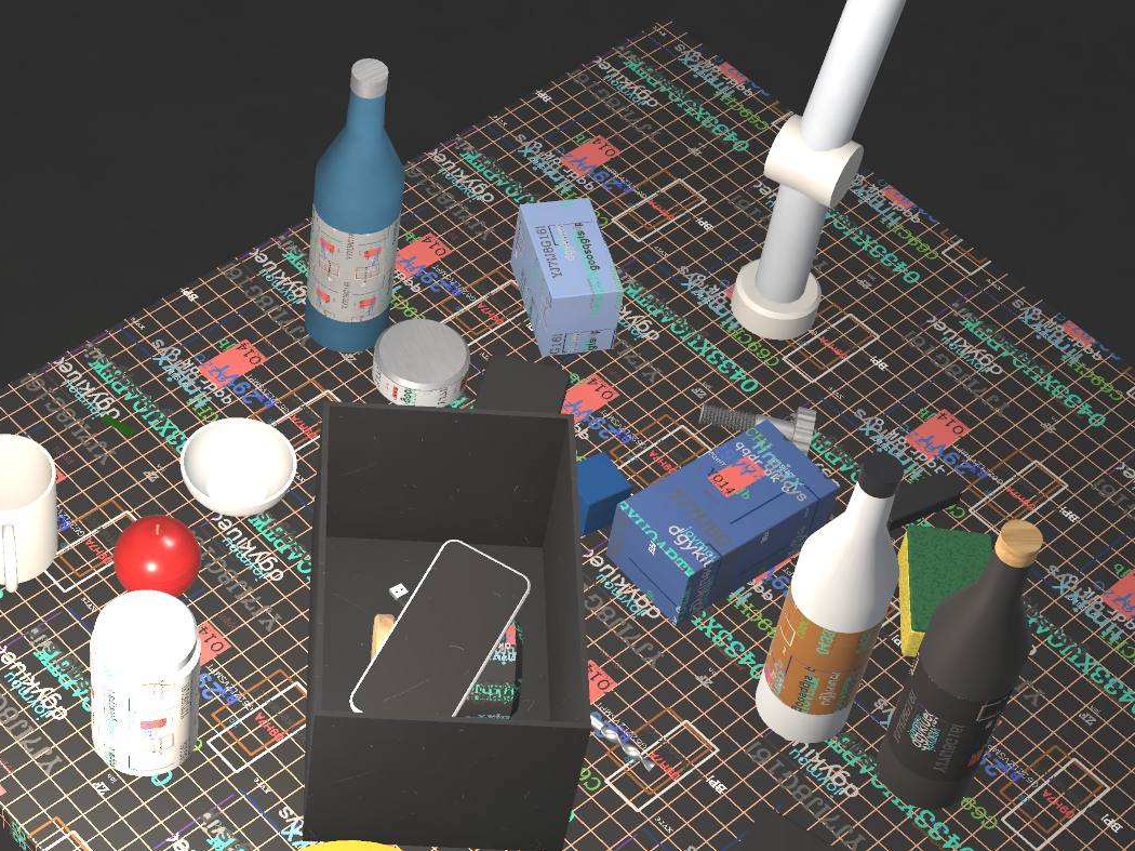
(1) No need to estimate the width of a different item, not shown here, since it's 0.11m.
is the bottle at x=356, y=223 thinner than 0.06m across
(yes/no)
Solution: no
